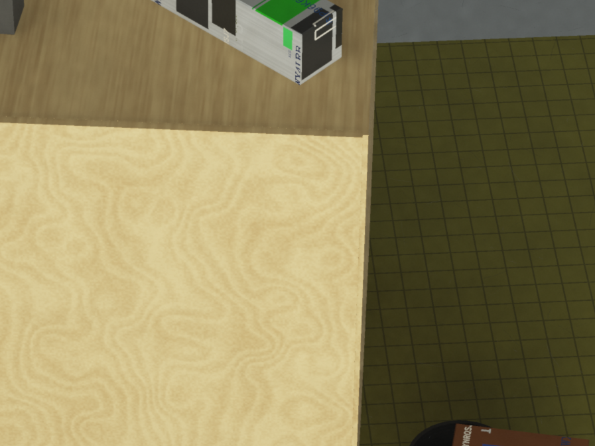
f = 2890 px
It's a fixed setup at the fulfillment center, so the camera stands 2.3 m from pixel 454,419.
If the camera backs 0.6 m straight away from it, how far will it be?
Going by the figure you gave, it's 2.9 m.
